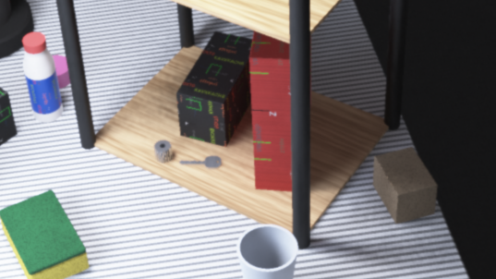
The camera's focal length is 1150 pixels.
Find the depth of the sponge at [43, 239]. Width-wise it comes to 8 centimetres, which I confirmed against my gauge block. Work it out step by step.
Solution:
Physical span ≈ 8.0 cm, as given
Edges: (14, 253), (72, 225)
Span in pixels = sqrt((72 - 14)^2 + (253 - 225)^2) = 64 px
Depth = focal length * physical span / span in pixels = 1150 * 8.0 / 64 = 143.8 cm
